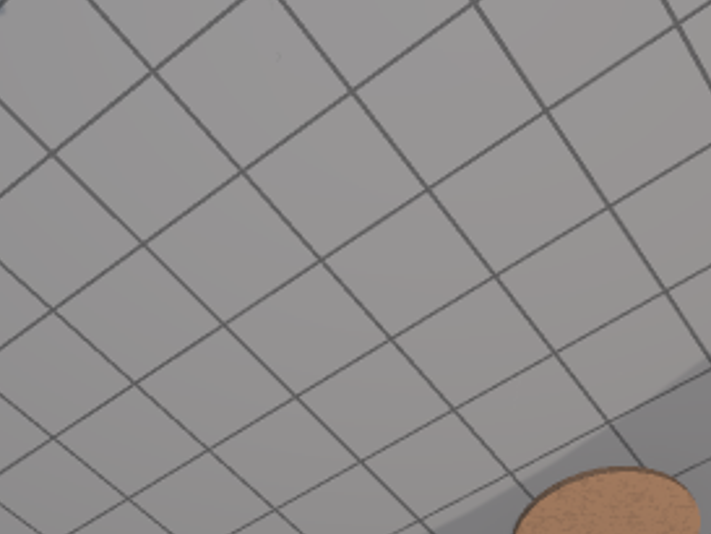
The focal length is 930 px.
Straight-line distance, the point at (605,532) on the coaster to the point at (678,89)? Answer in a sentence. The distance from the point at (605,532) on the coaster to the point at (678,89) is 228mm.
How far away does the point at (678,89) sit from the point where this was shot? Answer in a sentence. The z-distance from the camera to the point at (678,89) is 356mm.
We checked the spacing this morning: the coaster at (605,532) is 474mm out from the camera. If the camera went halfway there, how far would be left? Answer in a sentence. It works out to 237mm.
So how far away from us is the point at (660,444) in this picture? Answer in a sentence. The camera sees the point at (660,444) at a depth of 451mm.
